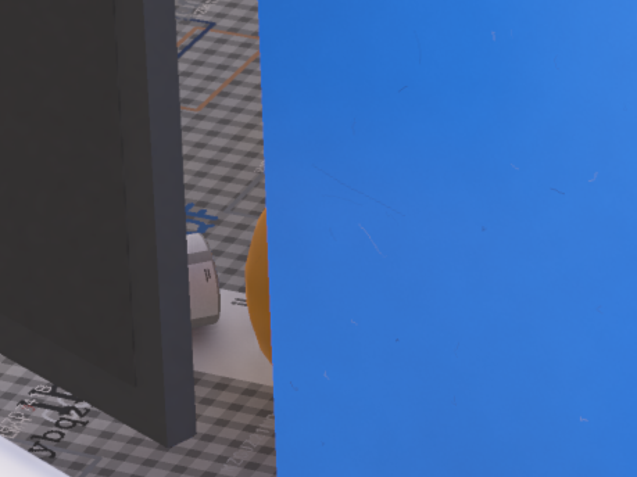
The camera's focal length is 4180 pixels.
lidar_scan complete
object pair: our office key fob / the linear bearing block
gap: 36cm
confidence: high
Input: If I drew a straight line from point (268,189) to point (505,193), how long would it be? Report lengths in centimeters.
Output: Roughly 6.3 centimetres
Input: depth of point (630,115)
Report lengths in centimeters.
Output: Roughly 86 centimetres
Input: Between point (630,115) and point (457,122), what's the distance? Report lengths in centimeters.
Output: Roughly 4.4 centimetres
